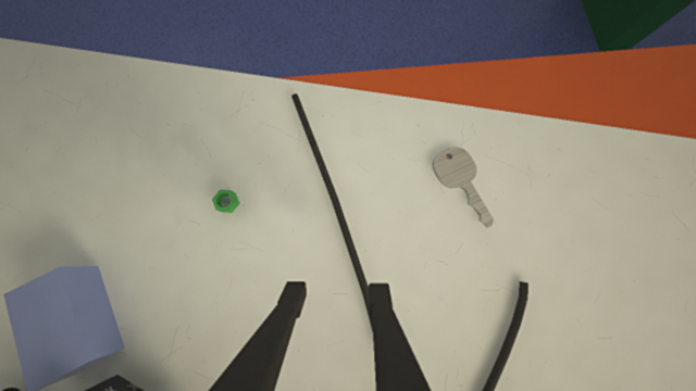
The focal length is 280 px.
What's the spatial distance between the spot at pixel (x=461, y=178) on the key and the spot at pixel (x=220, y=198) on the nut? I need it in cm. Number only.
15.2
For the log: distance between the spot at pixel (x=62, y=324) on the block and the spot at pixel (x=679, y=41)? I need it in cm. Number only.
196.2
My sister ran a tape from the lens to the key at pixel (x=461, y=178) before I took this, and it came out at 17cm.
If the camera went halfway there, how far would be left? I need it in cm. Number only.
8.5
